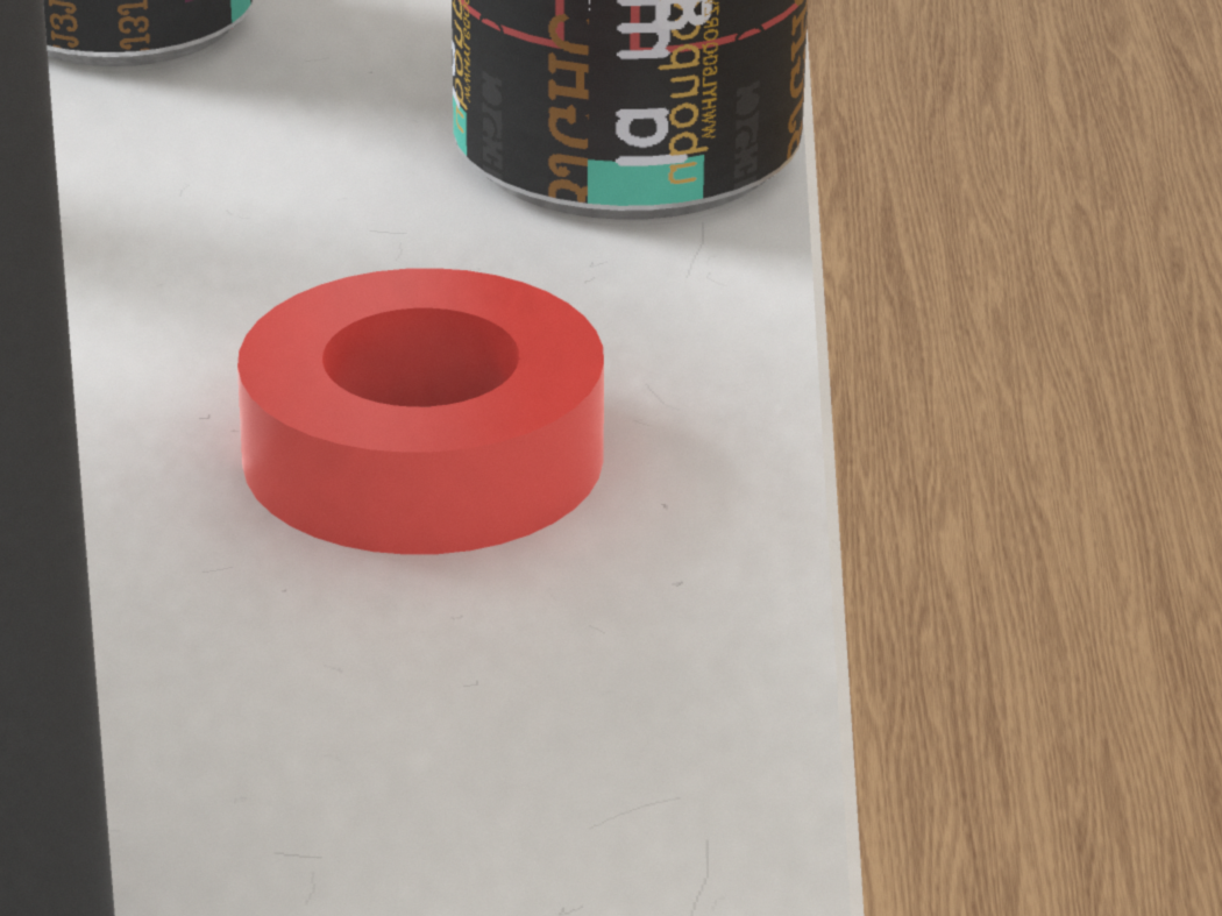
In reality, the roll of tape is 2.3 inches wide.
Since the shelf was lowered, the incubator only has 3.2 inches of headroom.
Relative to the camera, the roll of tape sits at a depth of 22.7 inches.
